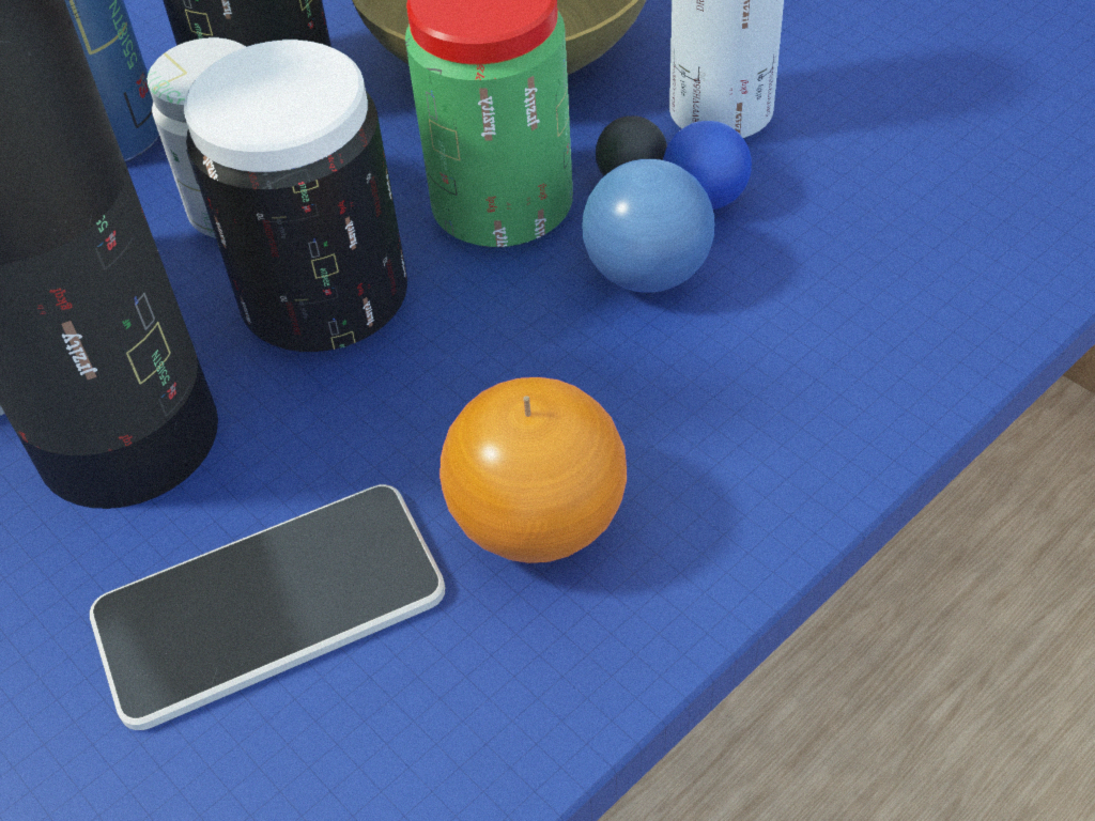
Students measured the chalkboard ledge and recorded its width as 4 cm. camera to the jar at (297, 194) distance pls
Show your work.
Real size ≈ 8.5 cm
Endpoints: (212, 223), (386, 167)
Size in pixels = √((386 - 212)² + (223 - 167)²) = 183 px
Focal length ≈ 1340 px
Depth = focal length × real size / size in pixels = 1340 × 8.5 / 183 = 62.2 cm
